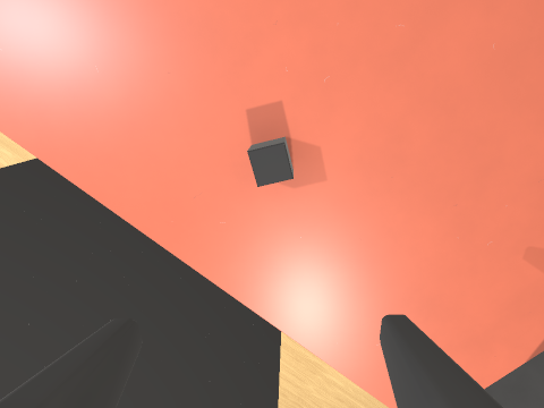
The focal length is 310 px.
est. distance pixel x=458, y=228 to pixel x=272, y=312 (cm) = 23.8
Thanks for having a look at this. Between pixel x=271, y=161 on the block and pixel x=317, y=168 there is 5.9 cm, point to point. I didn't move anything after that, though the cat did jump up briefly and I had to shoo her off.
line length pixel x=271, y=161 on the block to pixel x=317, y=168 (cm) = 5.9
